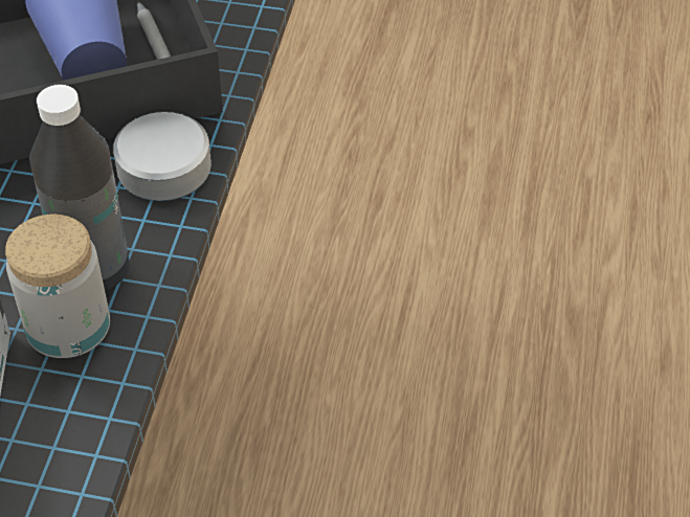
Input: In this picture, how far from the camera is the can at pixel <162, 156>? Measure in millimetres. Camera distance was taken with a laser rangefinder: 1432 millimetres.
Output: 1432 millimetres
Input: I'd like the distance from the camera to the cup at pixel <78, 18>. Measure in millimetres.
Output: 1488 millimetres
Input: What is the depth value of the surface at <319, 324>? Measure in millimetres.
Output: 2496 millimetres
